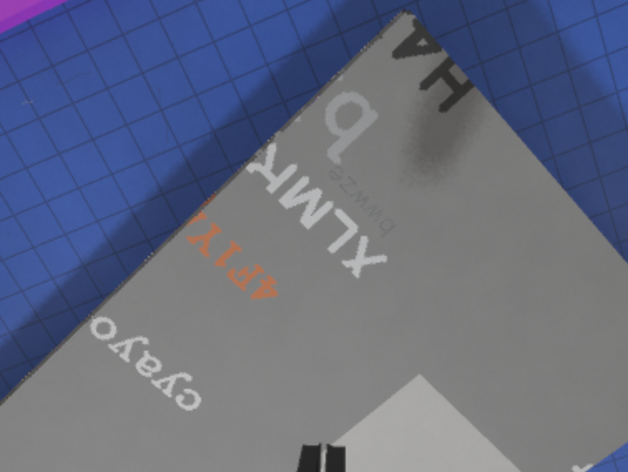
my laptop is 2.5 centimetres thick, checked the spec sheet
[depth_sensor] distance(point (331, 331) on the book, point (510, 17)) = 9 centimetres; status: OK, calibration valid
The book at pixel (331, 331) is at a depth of 18 centimetres.
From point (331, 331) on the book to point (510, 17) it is 9 centimetres.
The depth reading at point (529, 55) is 17 centimetres.
